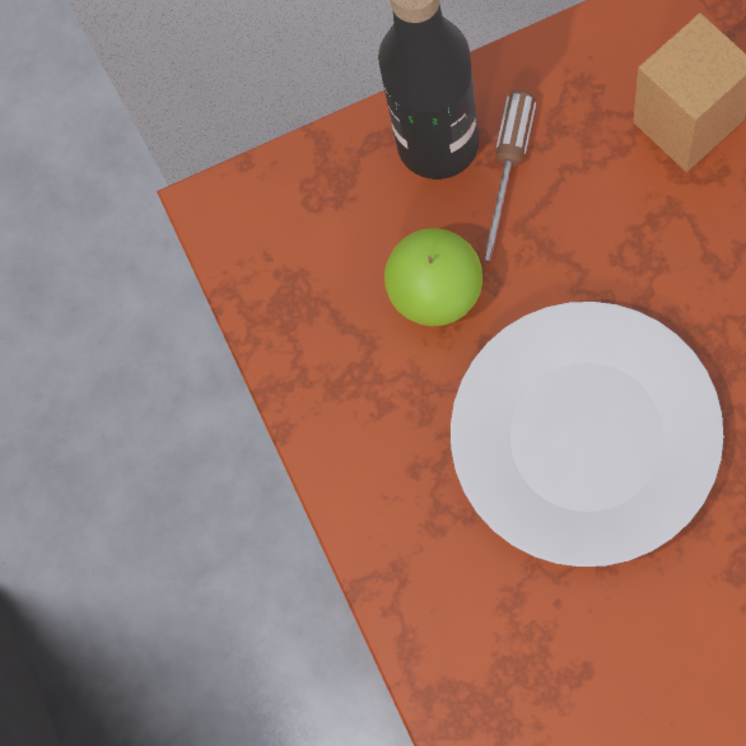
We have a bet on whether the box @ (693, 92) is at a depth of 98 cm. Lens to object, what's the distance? about 122.3 cm
